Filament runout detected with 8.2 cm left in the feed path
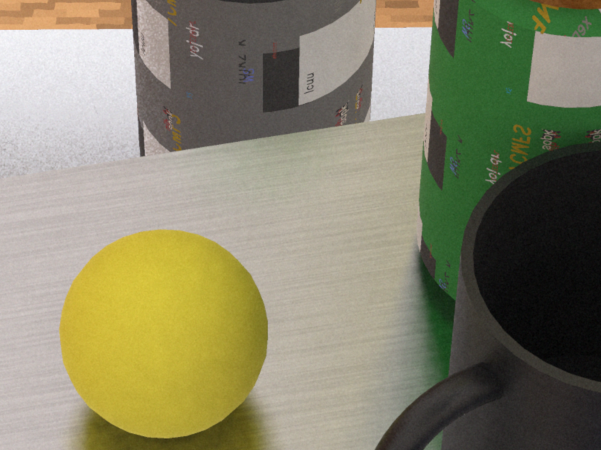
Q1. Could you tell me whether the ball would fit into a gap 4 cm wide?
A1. No

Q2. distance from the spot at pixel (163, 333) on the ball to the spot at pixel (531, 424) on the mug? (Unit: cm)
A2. 10 cm

